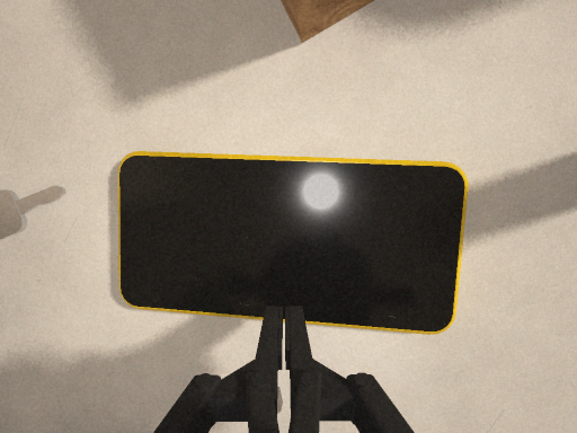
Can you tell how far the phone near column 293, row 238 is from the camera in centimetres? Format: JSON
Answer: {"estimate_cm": 14.3}
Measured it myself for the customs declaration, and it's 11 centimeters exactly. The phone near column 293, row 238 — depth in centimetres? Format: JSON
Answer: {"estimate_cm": 11}
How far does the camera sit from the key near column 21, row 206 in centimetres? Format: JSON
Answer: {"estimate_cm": 12.5}
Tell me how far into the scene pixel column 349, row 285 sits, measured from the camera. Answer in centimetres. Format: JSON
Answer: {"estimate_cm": 10.9}
